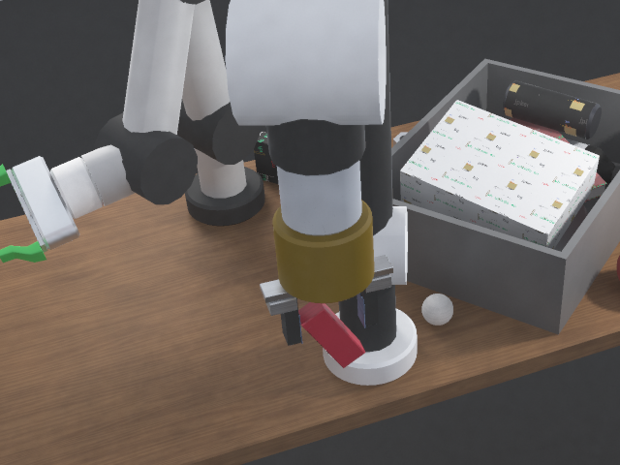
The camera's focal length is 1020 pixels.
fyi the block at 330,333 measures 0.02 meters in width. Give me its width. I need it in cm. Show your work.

True span = 2.0 cm (given)
No estimate is needed, so the answer is 2.0 cm.
